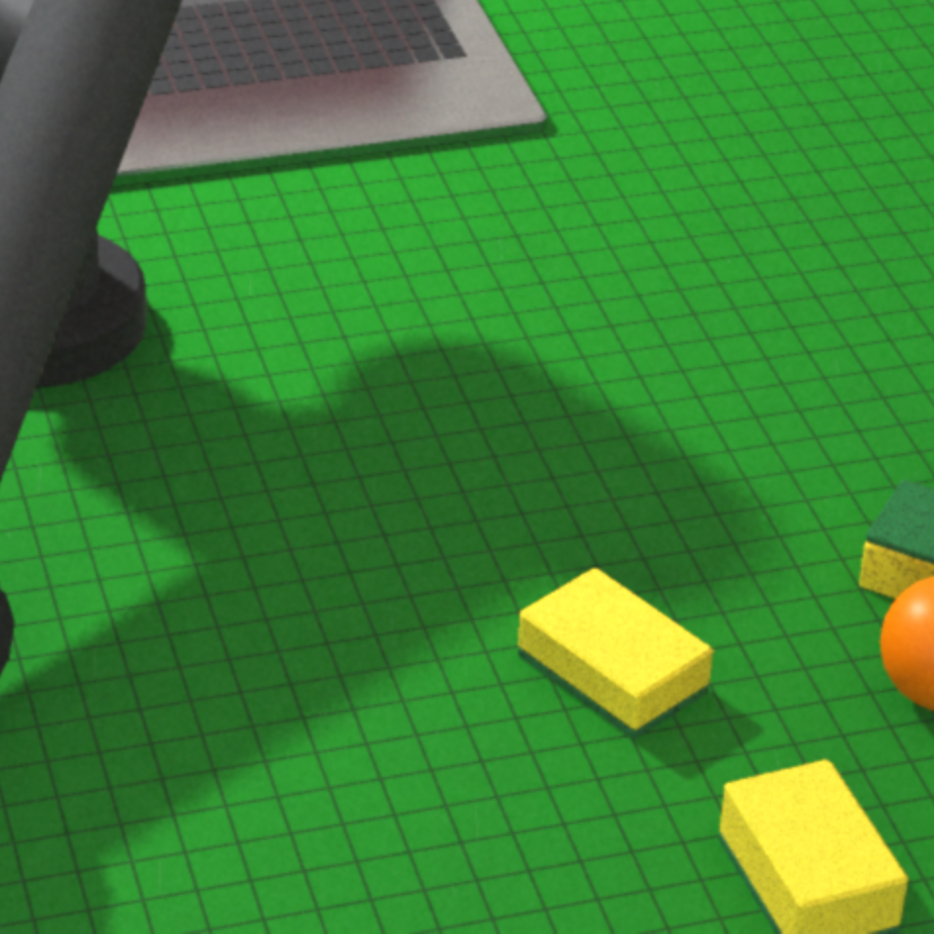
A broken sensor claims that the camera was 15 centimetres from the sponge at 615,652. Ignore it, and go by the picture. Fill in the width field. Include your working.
Depth ≈ 170.2 cm
Edges: (579, 700), (648, 604)
Span in the image = √((648 - 579)² + (700 - 604)²) = 118 px
Focal length ≈ 3150 px
Real span = depth · span in the image / focal length = 170.2 · 118 / 3150 = 6.4 cm
